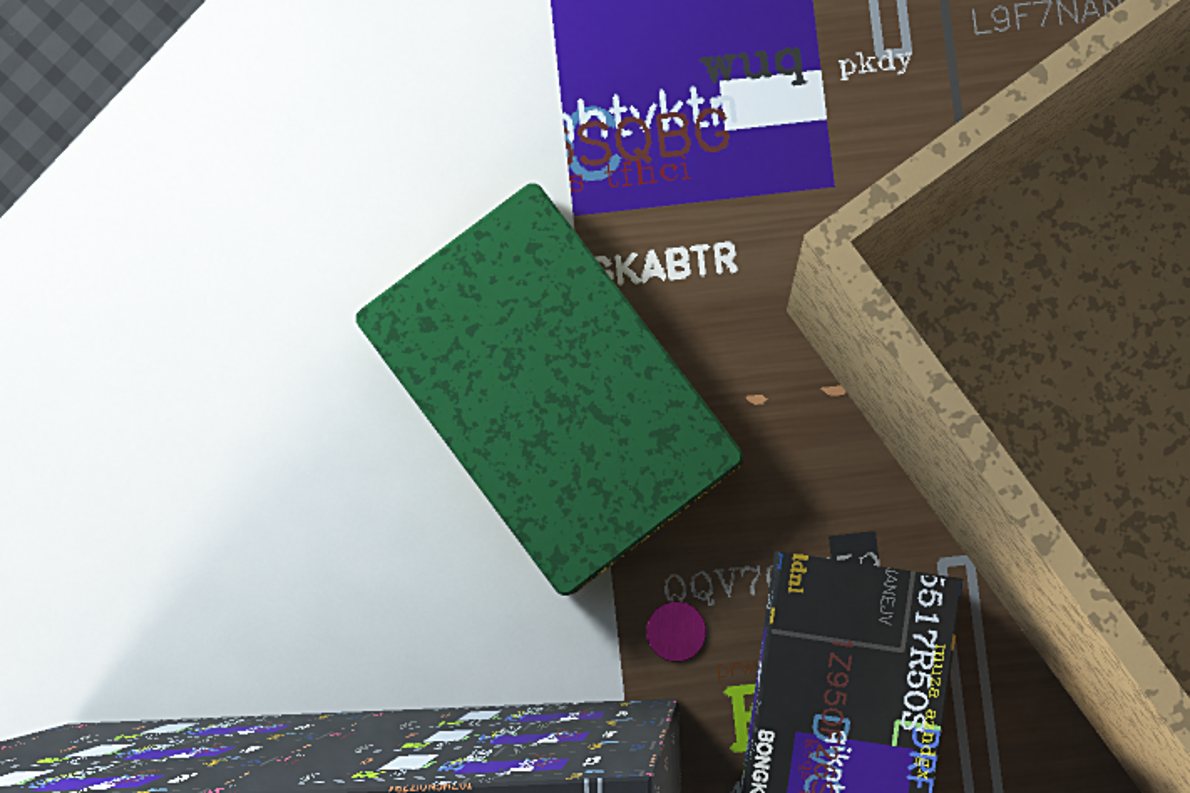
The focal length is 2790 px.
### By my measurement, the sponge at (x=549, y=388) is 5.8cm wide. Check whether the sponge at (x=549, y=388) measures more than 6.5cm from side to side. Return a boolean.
False

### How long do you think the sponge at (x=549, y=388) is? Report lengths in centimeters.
8.9cm

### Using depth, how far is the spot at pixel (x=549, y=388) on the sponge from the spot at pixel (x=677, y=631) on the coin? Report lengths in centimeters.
7.3cm

